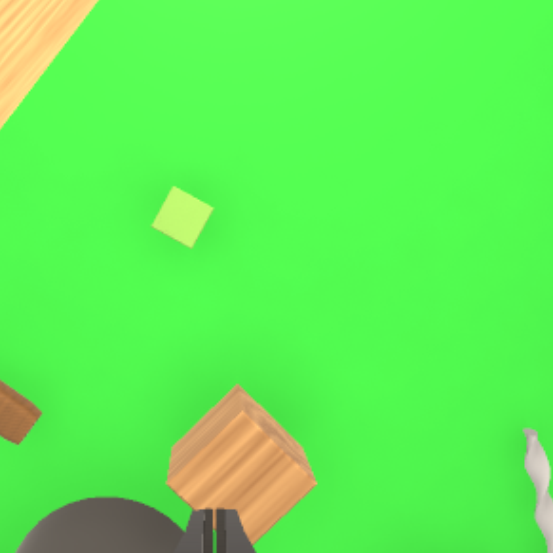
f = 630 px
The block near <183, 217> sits 25.3 centimeters from the camera.
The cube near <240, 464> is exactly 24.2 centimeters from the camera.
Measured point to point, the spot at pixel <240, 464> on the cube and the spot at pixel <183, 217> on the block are 9.9 centimeters apart.
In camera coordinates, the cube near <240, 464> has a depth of 24.2 centimeters.
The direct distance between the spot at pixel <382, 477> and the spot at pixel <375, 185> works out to 13.1 centimeters.
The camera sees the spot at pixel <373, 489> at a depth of 29.2 centimeters.
